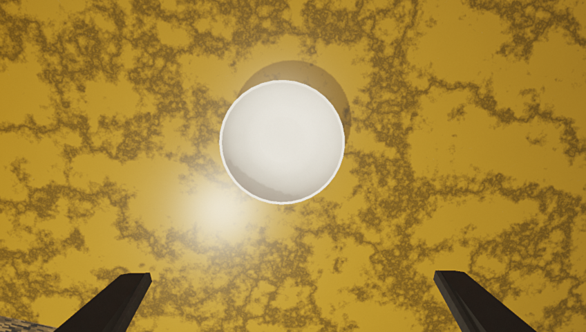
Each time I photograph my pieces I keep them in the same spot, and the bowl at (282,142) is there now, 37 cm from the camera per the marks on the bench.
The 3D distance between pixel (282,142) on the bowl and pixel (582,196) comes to 38 cm.
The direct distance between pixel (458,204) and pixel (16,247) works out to 54 cm.
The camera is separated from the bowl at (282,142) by 37 cm.
